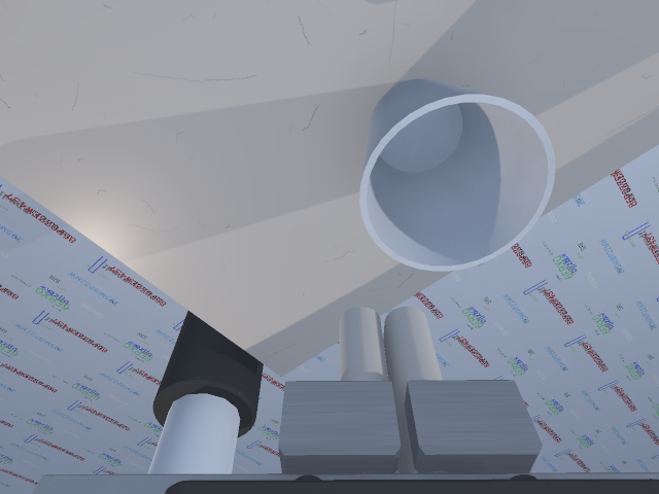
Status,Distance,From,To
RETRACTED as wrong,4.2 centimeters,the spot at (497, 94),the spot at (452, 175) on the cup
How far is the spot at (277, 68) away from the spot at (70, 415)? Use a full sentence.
Going straight from the spot at (277, 68) to the spot at (70, 415) covers 202.5 centimeters.

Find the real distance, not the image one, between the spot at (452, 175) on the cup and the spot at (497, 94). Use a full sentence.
The Euclidean distance from the spot at (452, 175) on the cup to the spot at (497, 94) measures 5.3 centimeters.

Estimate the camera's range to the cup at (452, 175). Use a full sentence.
In camera coordinates, the cup at (452, 175) has a depth of 25.4 centimeters.

